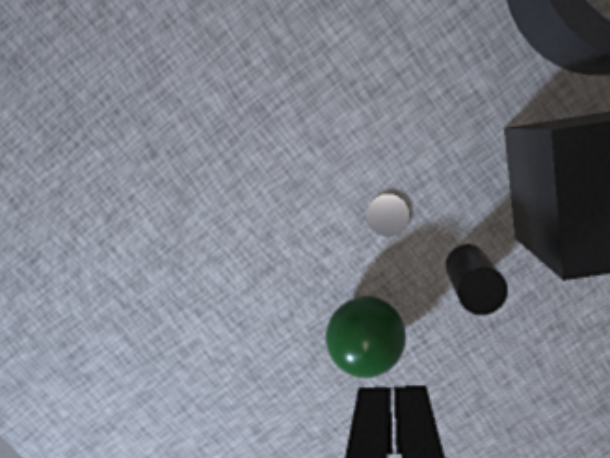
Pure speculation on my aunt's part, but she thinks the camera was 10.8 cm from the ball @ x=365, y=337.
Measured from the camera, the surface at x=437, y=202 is 24.4 cm away.
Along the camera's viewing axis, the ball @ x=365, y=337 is 22.4 cm out.
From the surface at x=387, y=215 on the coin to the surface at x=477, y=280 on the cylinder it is 6 cm.
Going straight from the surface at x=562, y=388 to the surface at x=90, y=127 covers 28 cm.
